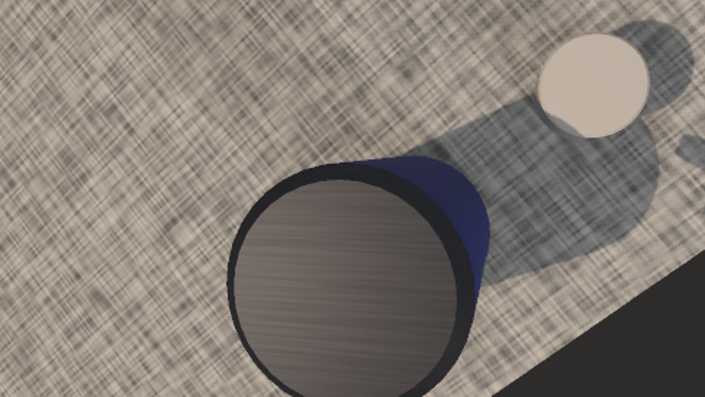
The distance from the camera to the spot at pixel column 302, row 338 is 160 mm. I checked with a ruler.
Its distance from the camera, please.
Based on your figure, 160 mm.
